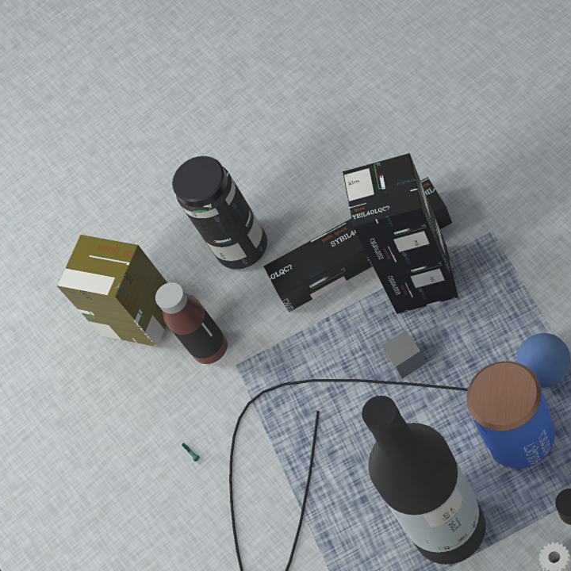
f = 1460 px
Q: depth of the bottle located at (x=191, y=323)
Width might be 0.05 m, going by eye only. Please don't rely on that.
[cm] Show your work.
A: True span ≈ 4.1 cm
Edge pixels: (175, 334), (206, 310)
Apparent span = √((206 - 175)² + (334 - 310)²) = 39 px
Distance = focal length × true span / apparent span = 1460 × 4.1 / 39 = 153.5 cm
